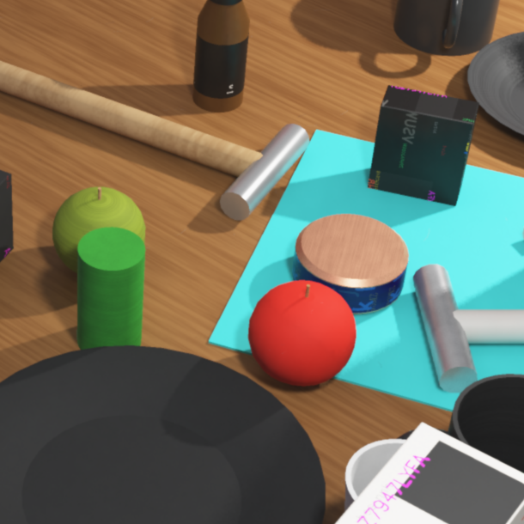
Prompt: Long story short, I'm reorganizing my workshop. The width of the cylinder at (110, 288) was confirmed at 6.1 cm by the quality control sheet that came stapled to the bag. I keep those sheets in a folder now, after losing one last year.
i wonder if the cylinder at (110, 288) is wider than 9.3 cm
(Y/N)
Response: N

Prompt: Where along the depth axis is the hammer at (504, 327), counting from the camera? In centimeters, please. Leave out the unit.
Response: 151.3

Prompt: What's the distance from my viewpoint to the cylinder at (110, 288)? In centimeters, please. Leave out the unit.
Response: 146.3

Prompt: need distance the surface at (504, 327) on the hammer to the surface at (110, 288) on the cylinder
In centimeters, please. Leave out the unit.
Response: 38.5

